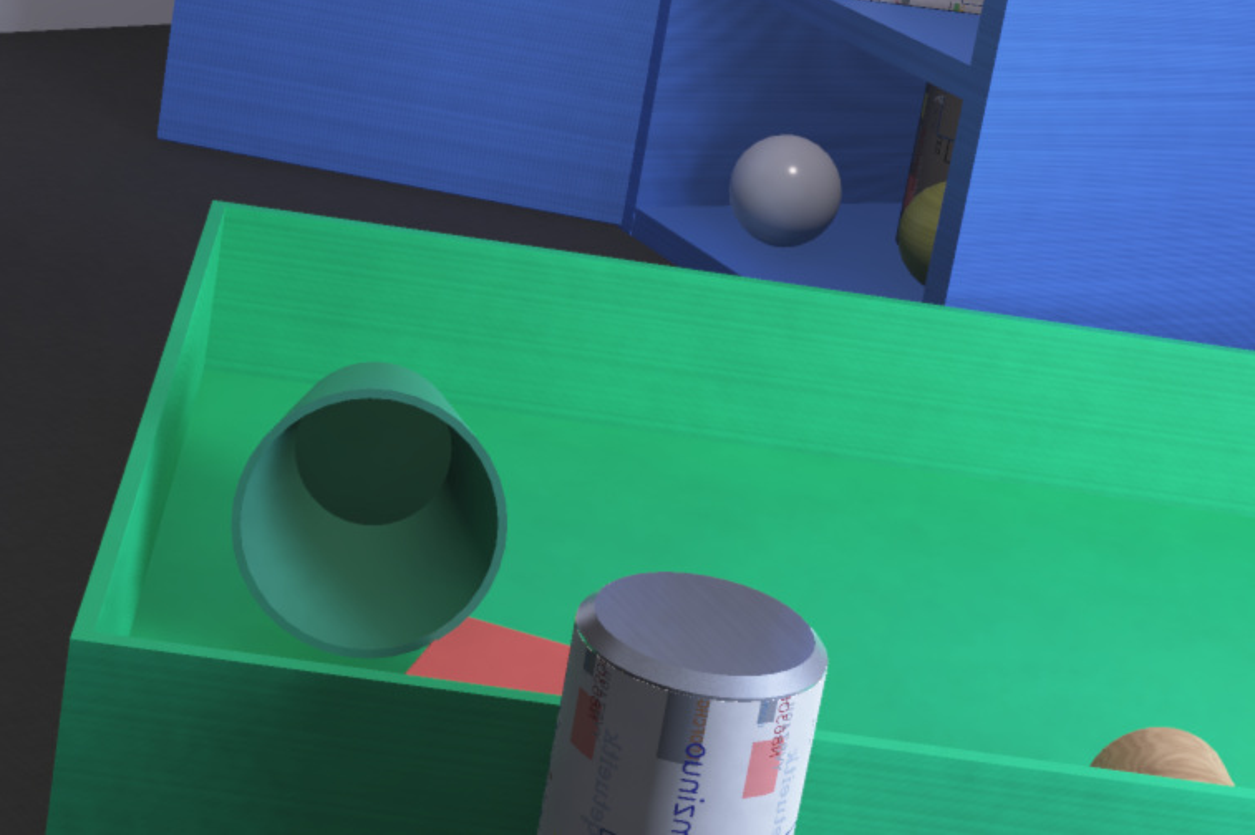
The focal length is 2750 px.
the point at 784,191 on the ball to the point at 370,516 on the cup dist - 43.1 centimetres
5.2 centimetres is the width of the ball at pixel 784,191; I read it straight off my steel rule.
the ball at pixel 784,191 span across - 5.2 centimetres
